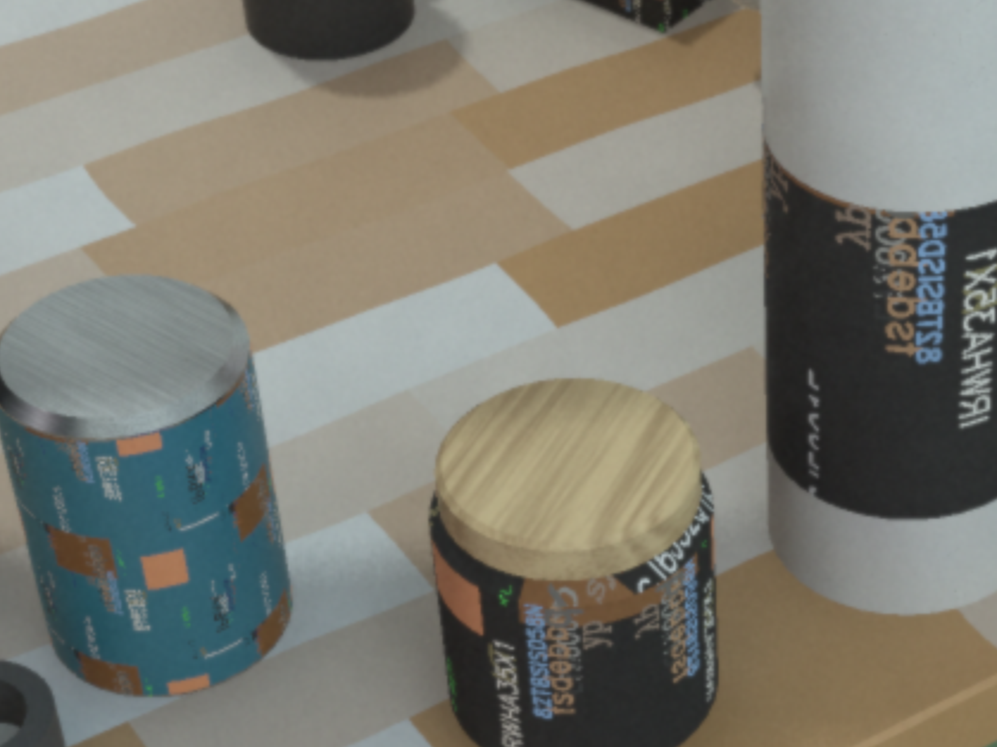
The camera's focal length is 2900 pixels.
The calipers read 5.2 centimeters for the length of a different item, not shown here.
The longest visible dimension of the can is 12.6 centimeters.
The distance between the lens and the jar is 80 centimeters.
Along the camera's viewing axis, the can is 81.7 centimeters out.
